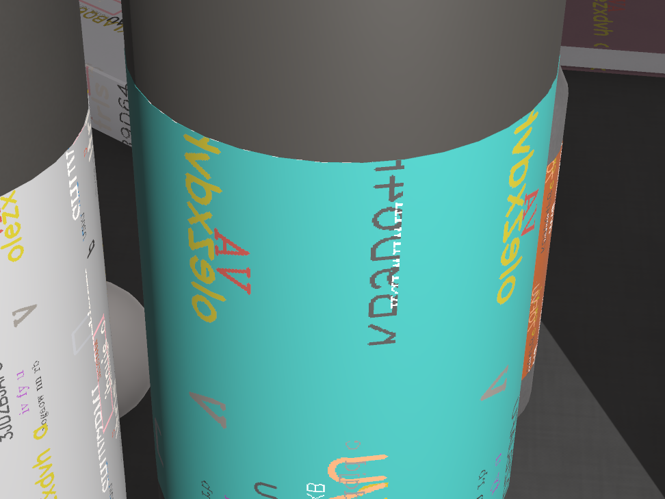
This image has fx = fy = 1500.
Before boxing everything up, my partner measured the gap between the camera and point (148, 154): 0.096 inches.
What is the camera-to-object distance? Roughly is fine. Roughly 12 inches. The 0.096 inches figure must have the wrong number or unit.
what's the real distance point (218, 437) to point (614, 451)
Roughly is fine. ~6 inches
